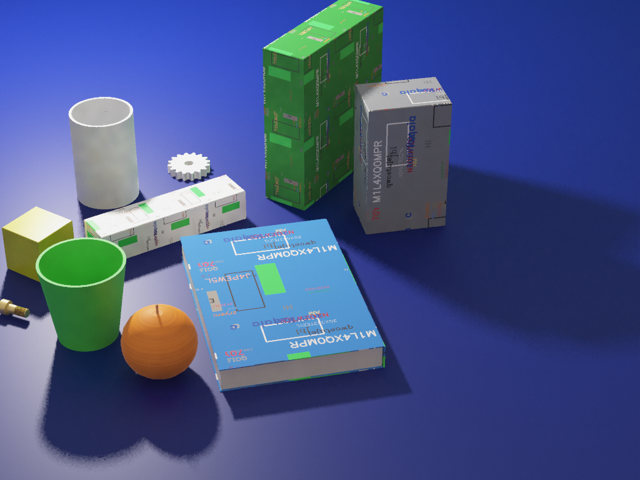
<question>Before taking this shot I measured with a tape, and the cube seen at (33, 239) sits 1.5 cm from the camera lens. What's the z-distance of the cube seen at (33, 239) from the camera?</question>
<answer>Roughly 1.54 m. The 1.5 cm figure must have the wrong number or unit.</answer>
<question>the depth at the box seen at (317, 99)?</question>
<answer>About 1.64 m.</answer>
